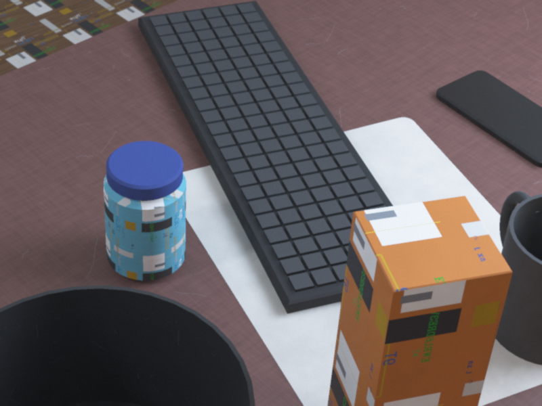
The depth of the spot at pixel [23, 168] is 106.3 cm.
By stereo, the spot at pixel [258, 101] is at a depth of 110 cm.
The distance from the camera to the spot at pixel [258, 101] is 110 cm.
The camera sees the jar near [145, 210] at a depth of 88.2 cm.
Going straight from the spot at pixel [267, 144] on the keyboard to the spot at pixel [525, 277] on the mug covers 28.9 cm.
